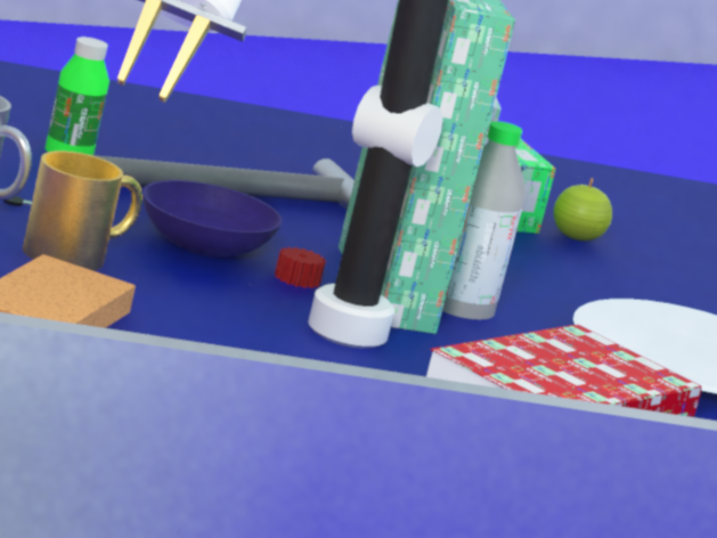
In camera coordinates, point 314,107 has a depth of 641 cm.
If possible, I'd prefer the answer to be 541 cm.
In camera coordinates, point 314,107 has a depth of 641 cm.
